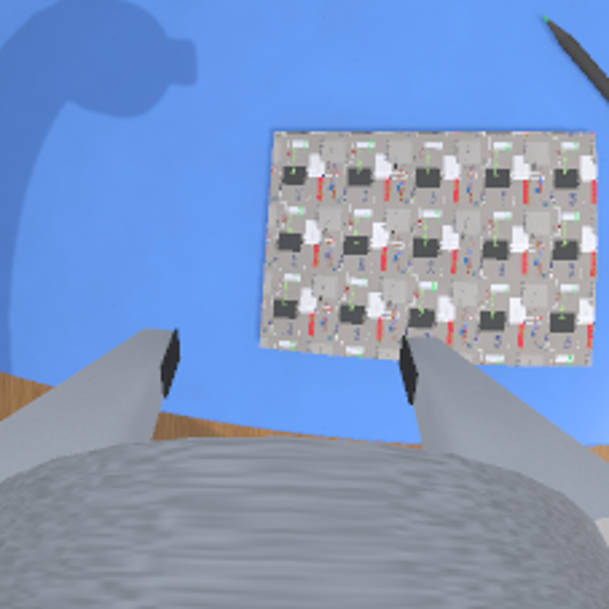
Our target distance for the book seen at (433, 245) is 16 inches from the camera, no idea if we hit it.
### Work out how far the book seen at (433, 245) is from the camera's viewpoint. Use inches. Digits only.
15.7

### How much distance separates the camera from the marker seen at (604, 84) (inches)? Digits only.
14

